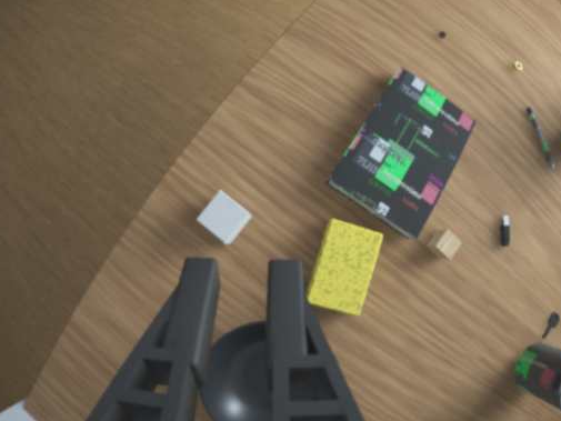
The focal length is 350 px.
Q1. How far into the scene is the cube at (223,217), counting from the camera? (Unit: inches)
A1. 13.8

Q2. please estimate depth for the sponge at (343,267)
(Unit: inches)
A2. 14.3

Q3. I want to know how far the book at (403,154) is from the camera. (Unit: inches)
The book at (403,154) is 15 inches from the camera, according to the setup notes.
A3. 15

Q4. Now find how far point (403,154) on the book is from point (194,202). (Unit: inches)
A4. 9.9

